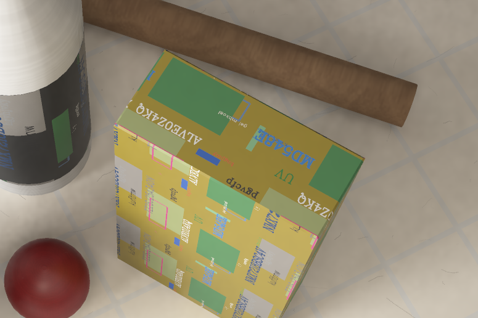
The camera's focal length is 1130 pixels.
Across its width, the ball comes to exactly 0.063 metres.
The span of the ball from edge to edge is 0.063 metres.
